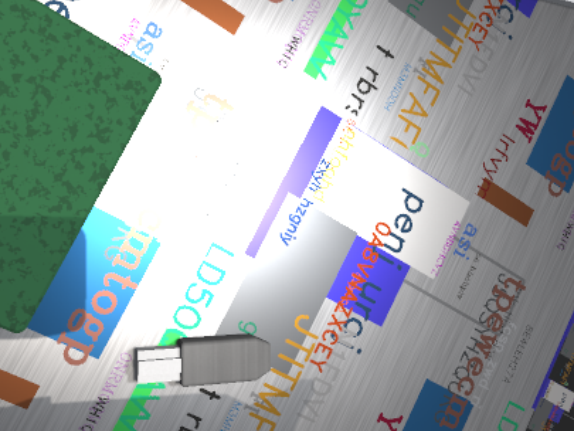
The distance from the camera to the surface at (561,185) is 30.5 centimeters.
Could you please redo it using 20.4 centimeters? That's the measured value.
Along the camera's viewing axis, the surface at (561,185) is 20.4 centimeters out.
